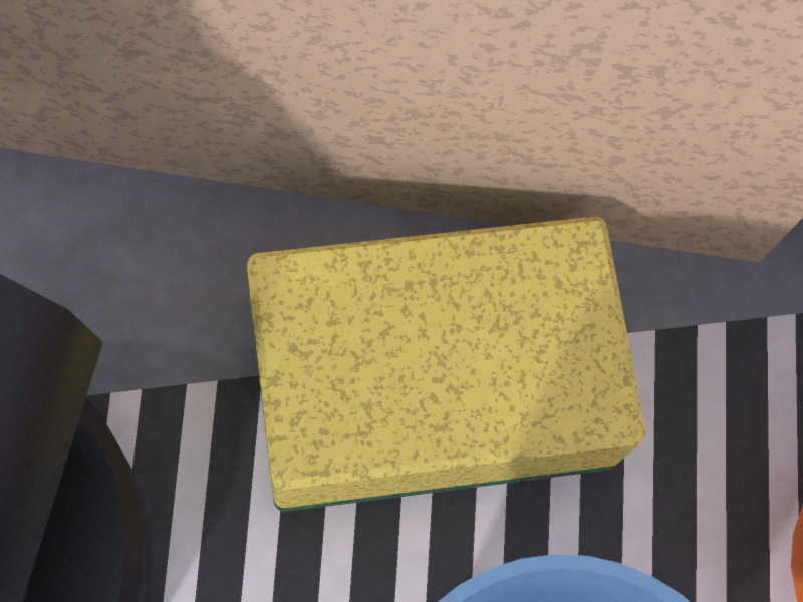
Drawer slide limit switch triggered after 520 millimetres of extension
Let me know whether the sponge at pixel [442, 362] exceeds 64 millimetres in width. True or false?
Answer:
True
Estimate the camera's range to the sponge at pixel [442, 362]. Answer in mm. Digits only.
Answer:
379
